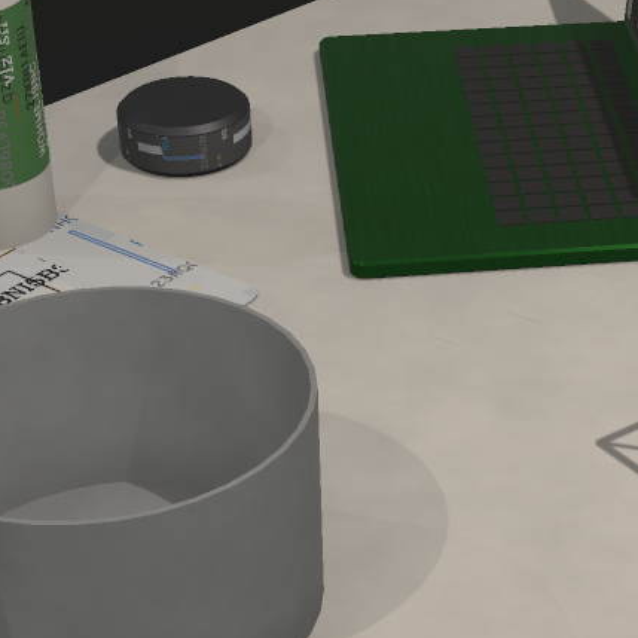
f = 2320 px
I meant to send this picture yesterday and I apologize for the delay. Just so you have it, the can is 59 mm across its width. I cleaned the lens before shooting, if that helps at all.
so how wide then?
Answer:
59 mm
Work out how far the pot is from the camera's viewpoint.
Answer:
838 mm
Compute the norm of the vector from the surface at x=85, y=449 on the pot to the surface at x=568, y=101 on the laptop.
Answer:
360 mm
